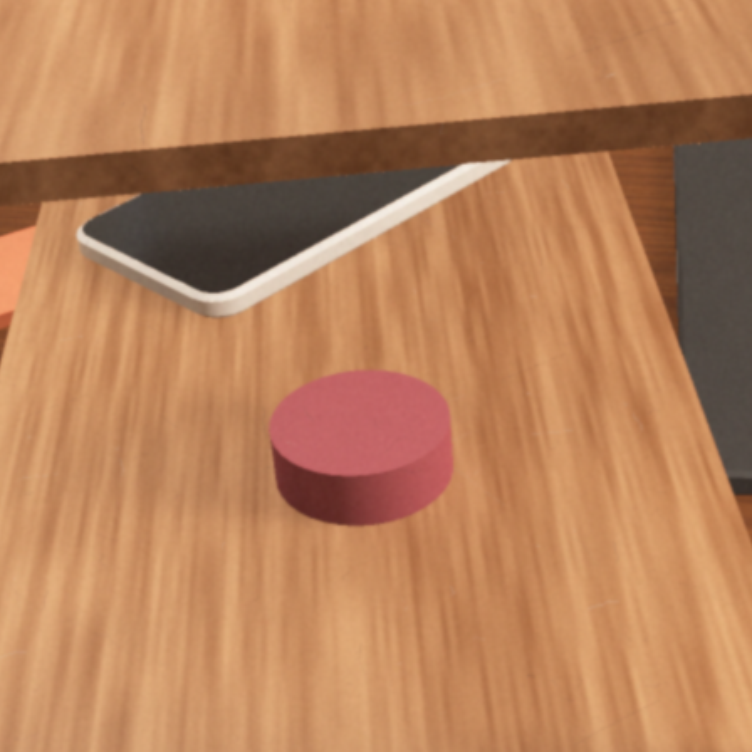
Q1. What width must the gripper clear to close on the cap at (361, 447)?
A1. 4.3 cm

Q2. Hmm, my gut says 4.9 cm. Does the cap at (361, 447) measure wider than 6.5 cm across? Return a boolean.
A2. false

